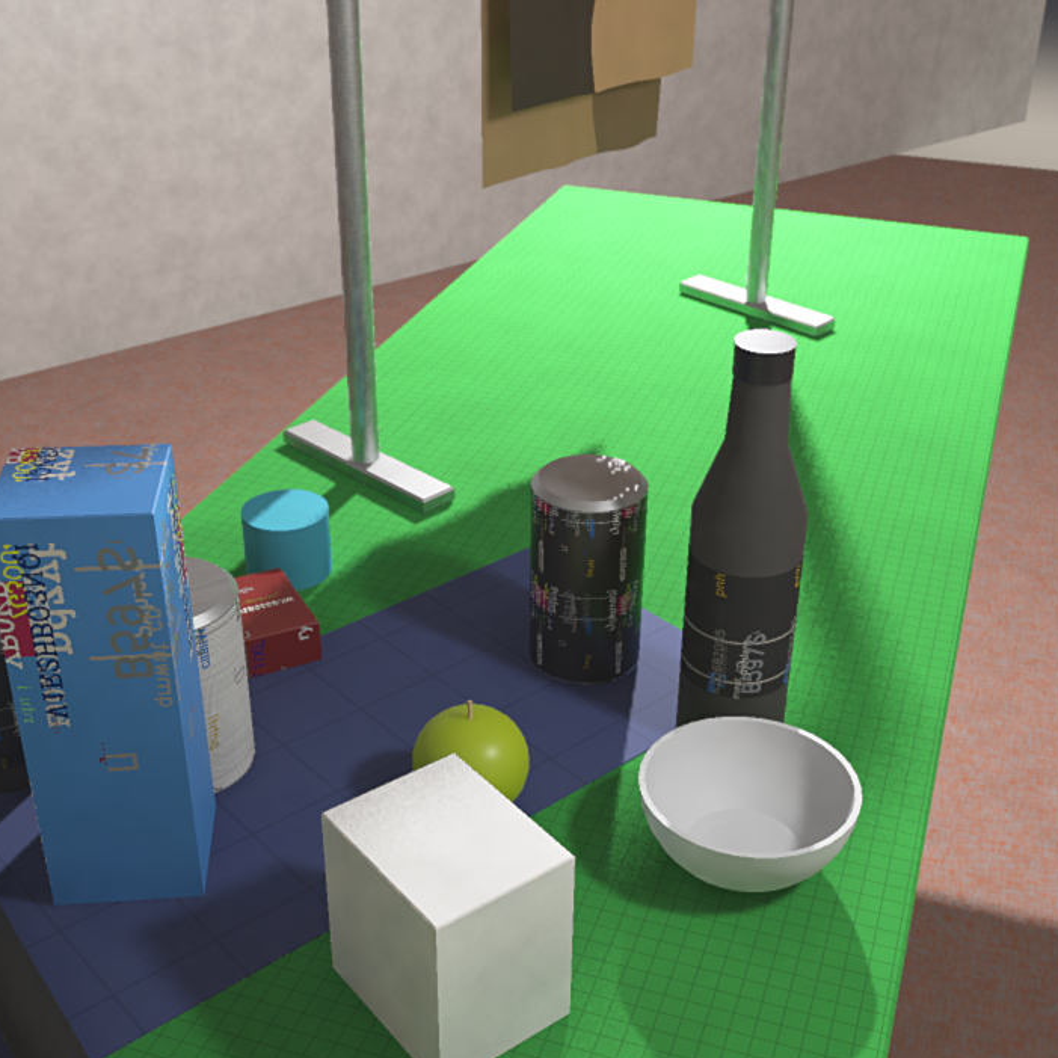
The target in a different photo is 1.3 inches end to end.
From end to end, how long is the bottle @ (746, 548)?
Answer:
8.2 inches.
